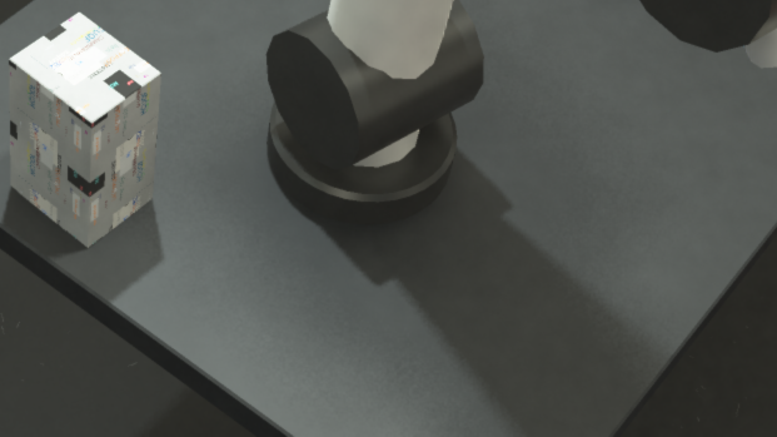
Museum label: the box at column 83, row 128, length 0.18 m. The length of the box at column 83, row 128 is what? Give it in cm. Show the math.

Real span = 18.0 cm, as given
No estimate is needed, so the answer is 18.0 cm.
